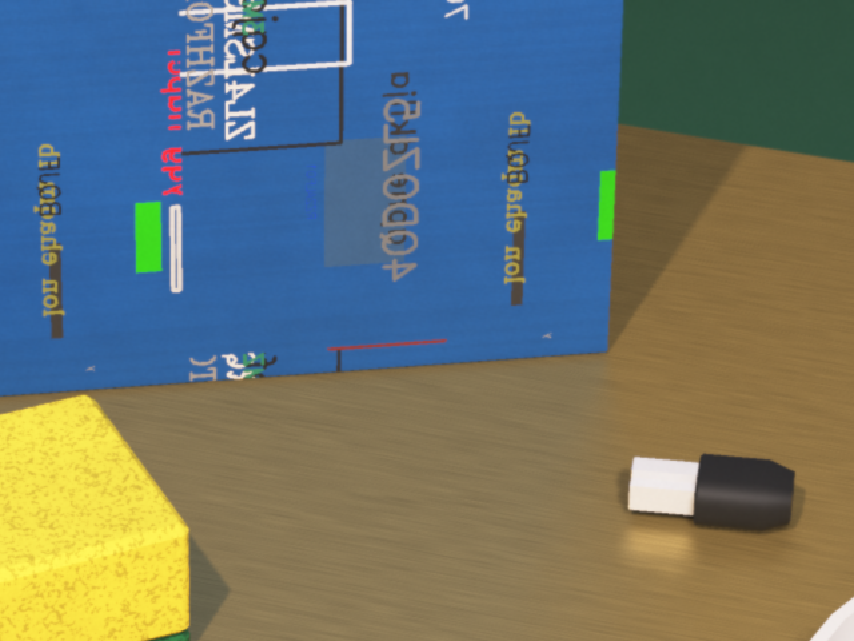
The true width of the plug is 17 mm.
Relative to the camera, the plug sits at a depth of 1160 mm.
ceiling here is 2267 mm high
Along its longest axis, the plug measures 37 mm.
